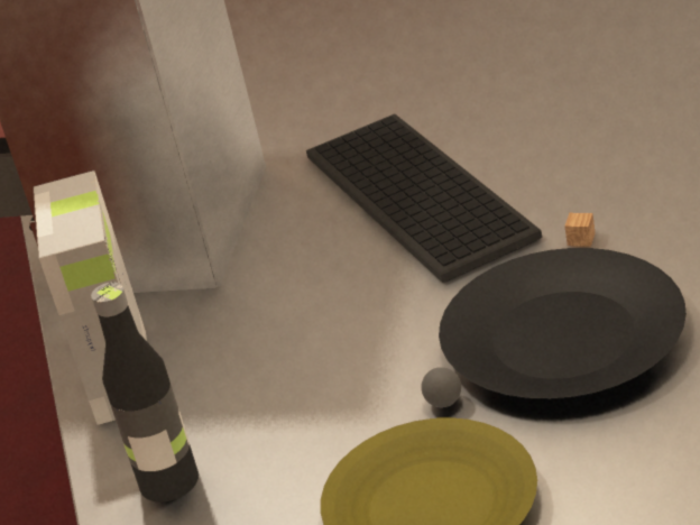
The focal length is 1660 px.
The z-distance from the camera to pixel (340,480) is 1.57 m.
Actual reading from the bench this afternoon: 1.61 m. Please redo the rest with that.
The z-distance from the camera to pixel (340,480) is 1.61 m.
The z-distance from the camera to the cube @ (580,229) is 1.87 m.
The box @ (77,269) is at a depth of 1.68 m.
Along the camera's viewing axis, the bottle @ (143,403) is 1.59 m out.
